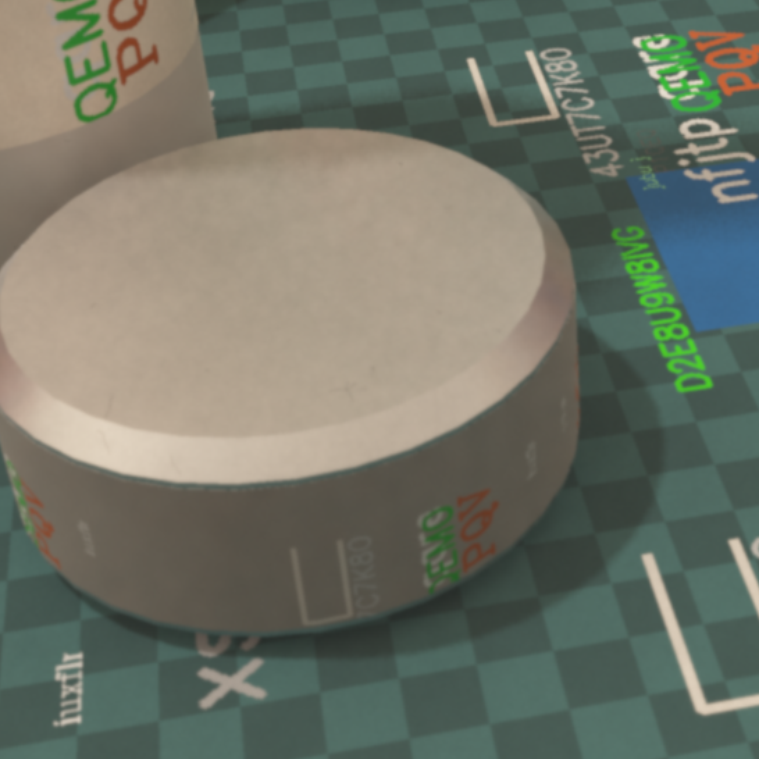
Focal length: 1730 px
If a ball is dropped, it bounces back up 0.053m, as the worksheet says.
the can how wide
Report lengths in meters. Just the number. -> 0.079
